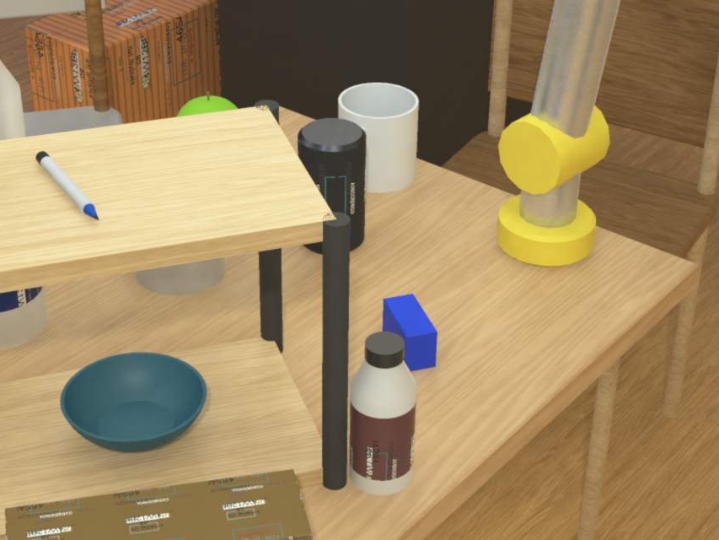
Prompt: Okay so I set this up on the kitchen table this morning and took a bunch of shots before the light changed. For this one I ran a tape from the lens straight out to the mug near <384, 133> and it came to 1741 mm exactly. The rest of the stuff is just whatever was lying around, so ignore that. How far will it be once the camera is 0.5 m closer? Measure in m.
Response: 1.241 m

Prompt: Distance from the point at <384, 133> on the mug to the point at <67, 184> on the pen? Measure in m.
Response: 0.603 m

